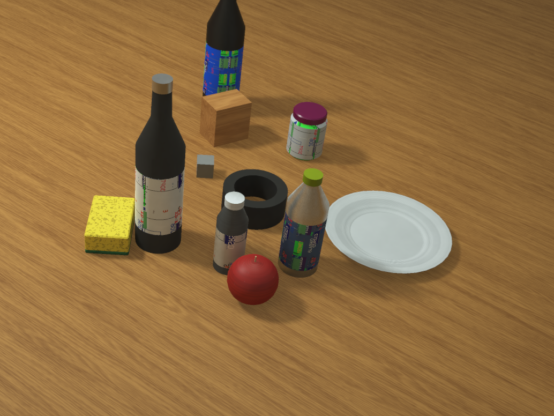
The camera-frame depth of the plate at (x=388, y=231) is 55in.
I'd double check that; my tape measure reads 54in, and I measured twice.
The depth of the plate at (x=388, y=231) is 54in.
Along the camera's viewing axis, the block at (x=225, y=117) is 59in out.
